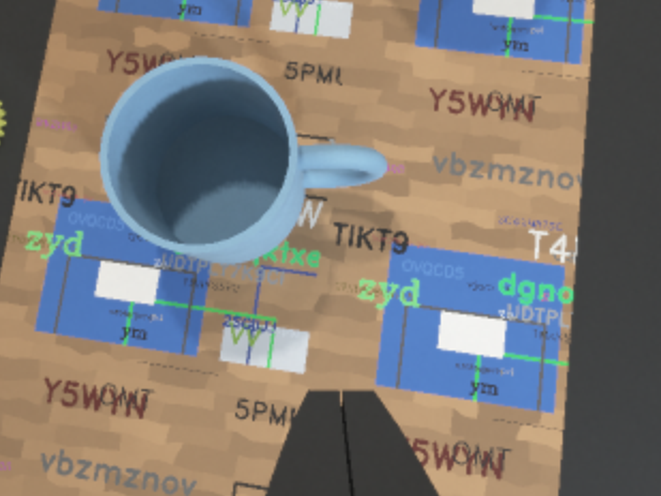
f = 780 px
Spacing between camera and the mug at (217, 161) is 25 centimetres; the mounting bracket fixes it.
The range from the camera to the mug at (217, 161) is 25 centimetres.
